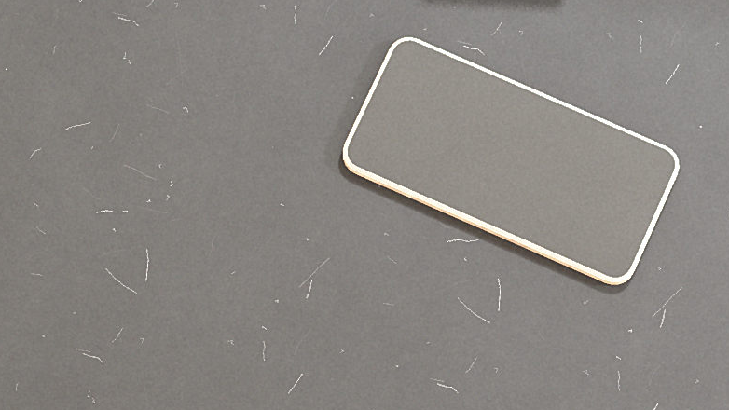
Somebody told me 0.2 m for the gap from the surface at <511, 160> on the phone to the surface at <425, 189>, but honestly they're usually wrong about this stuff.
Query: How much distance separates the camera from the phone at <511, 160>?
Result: approx. 1.75 m
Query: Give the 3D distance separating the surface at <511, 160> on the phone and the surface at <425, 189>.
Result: approx. 0.05 m
